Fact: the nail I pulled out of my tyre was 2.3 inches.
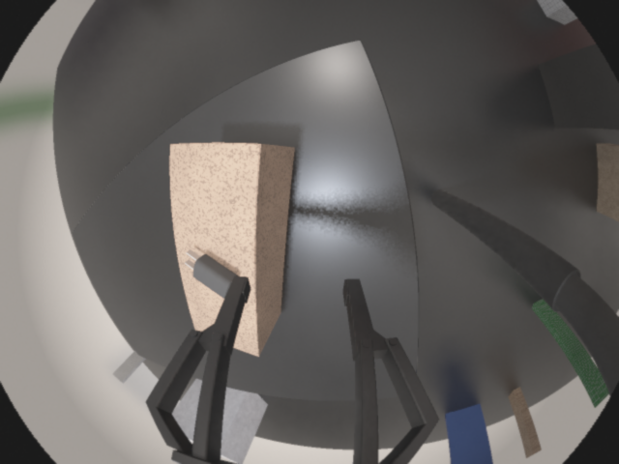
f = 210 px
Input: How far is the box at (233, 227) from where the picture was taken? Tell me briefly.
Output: Maybe 6.5 inches.
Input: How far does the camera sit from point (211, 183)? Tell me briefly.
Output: 6.2 inches from the camera.
